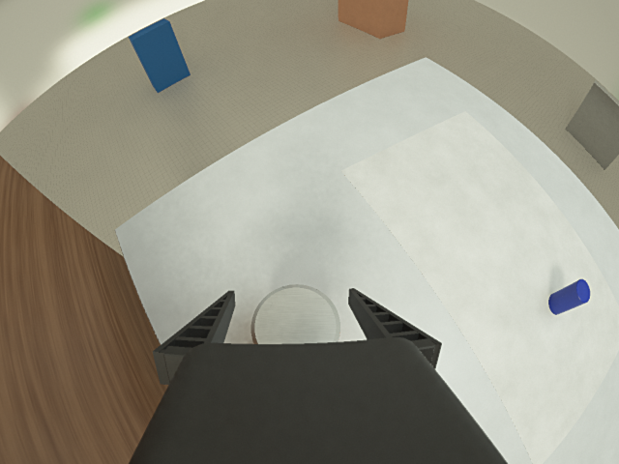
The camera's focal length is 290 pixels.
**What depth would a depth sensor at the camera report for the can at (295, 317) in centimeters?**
about 22.8 cm

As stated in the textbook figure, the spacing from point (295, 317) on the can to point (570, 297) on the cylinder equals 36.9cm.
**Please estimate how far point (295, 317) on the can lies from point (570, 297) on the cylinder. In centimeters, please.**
36.9 cm

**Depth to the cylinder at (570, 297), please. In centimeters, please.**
about 27.4 cm

